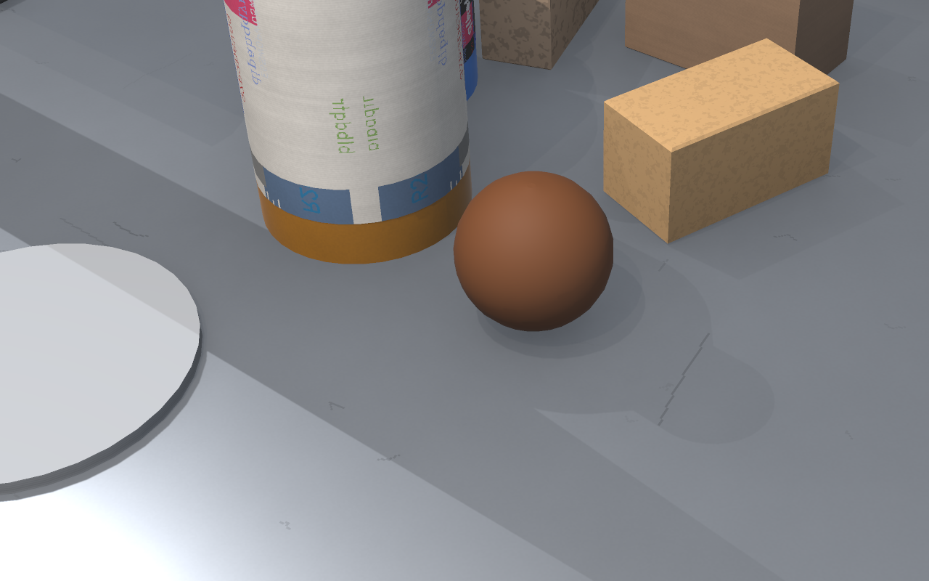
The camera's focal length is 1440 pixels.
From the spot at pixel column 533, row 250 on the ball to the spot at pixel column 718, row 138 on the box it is 77 mm.
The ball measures 43 mm across.
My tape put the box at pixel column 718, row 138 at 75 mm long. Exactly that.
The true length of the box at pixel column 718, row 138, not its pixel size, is 75 mm.
